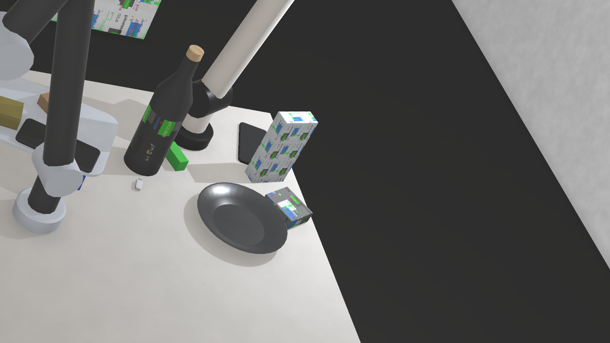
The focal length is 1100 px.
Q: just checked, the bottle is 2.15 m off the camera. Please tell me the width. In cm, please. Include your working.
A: Distance = 215.0 cm (given)
Edges: (150, 101), (184, 118)
Apparent size = sqrt((184 - 150)^2 + (118 - 101)^2) = 38 px
Actual size = distance * apparent size / focal length = 215.0 * 38 / 1100 = 7.4 cm
